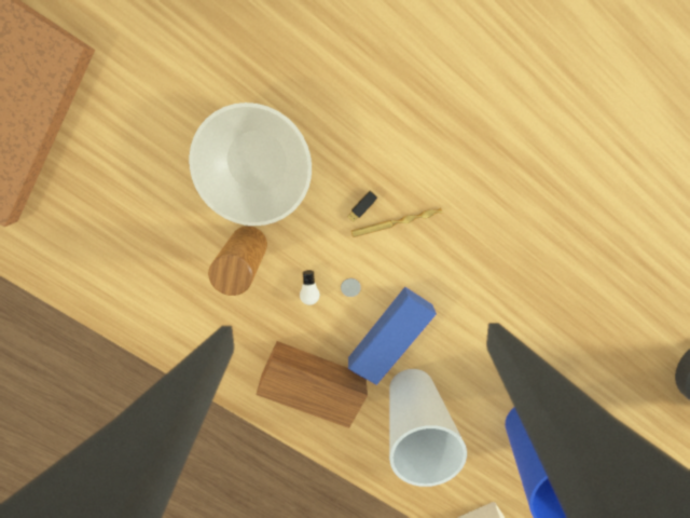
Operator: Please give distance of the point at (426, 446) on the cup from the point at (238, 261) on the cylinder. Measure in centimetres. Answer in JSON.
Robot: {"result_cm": 26.6}
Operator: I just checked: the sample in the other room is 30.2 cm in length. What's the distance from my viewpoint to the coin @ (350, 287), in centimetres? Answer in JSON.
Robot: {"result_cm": 46.4}
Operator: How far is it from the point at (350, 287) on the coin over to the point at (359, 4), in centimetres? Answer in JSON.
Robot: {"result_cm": 25.2}
